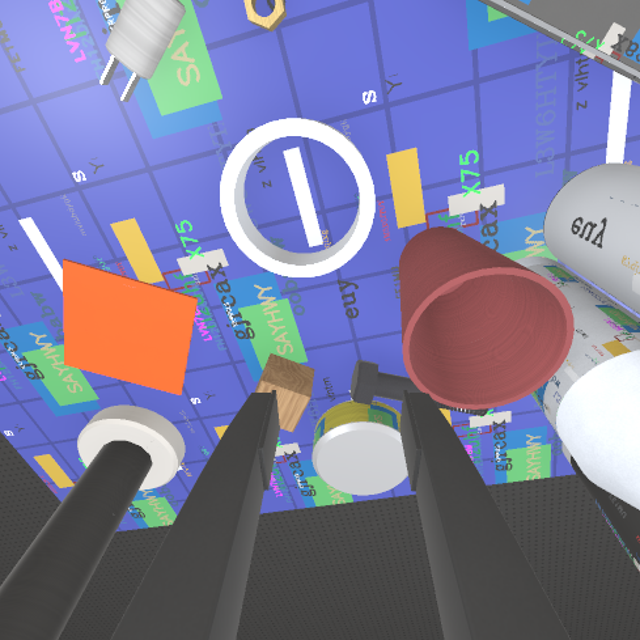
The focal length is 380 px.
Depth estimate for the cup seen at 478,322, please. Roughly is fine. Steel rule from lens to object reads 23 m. Roughly 23 cm. The 23 m figure must have the wrong number or unit.
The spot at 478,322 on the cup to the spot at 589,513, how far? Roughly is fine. 170 cm.
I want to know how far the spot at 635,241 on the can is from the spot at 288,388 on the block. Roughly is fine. 22 cm.
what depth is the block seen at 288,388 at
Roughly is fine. 28 cm.
